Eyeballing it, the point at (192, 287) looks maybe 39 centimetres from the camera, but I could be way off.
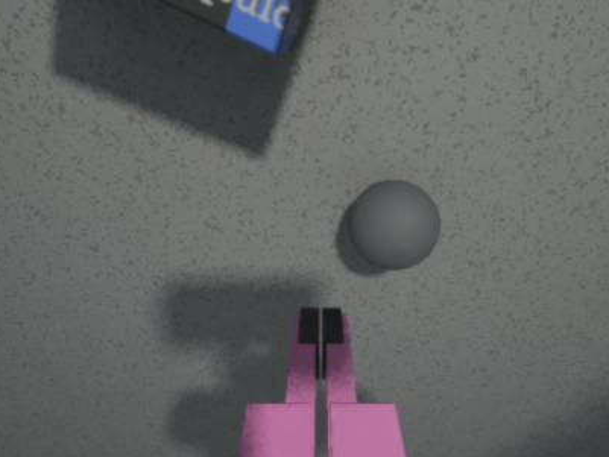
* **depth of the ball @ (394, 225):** 13.3 centimetres
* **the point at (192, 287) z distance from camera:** 20.8 centimetres
